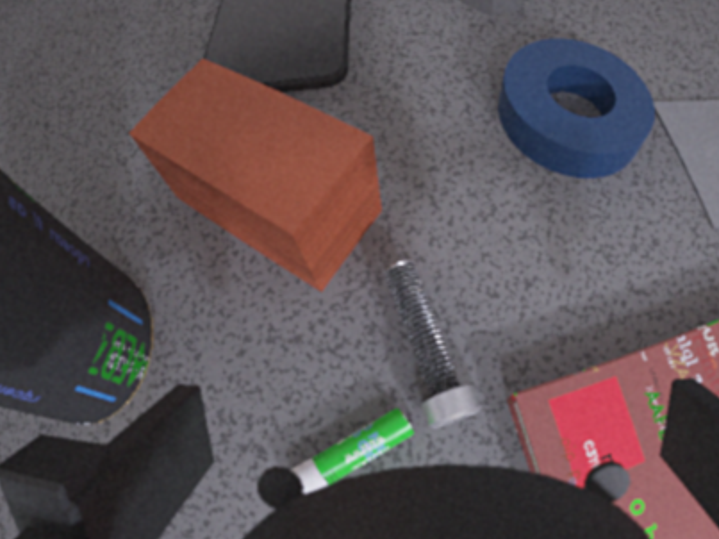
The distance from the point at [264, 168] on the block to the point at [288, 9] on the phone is 14.2 cm.
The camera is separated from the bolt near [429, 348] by 16.1 cm.
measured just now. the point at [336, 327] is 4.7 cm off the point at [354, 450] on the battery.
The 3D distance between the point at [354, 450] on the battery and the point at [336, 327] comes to 4.7 cm.
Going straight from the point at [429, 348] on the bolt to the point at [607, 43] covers 19.8 cm.
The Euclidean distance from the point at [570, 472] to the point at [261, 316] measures 12.4 cm.
